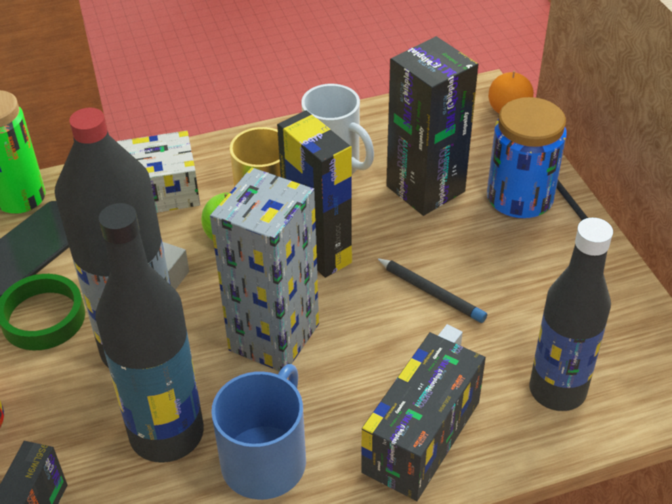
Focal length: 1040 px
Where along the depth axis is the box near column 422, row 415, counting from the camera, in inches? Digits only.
37.9
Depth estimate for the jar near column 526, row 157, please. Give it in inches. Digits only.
46.5
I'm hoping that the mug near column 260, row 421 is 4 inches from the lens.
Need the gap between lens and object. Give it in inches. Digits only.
40.9
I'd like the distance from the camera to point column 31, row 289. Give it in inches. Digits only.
46
